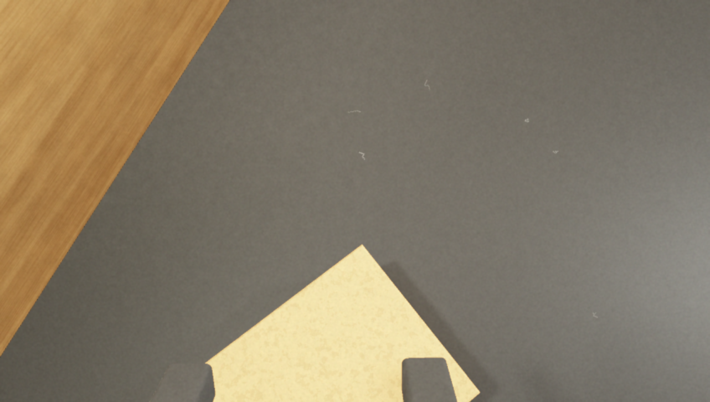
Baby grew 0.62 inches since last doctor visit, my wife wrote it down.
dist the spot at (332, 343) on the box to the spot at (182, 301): 4.1 inches
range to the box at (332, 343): 8.3 inches
